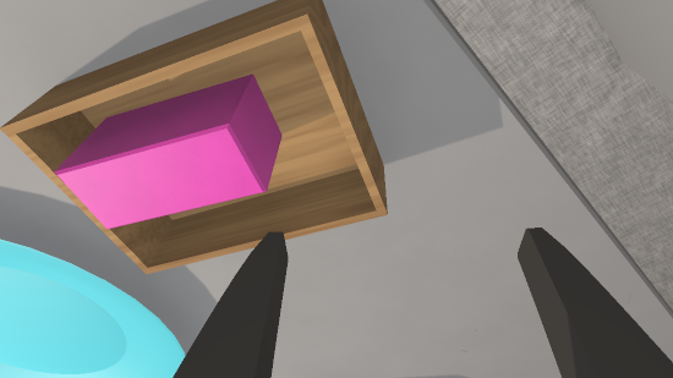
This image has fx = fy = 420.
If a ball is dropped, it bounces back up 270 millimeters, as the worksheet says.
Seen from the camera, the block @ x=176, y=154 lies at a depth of 162 millimeters.
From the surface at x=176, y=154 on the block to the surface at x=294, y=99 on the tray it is 61 millimeters.
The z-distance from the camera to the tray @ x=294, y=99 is 196 millimeters.
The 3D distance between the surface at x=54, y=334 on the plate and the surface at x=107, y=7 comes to 271 millimeters.
